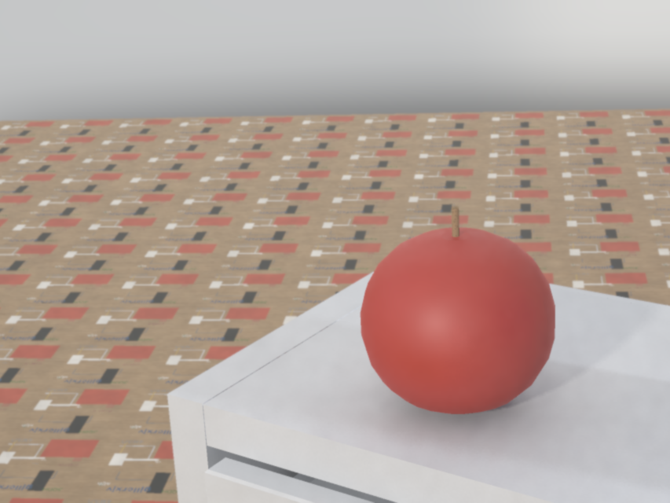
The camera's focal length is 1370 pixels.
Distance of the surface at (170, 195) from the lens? 424.6 cm
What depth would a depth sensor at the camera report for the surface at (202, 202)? 416.2 cm
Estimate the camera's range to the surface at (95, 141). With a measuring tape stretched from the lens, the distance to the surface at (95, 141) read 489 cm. 489 cm
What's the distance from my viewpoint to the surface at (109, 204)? 418.8 cm
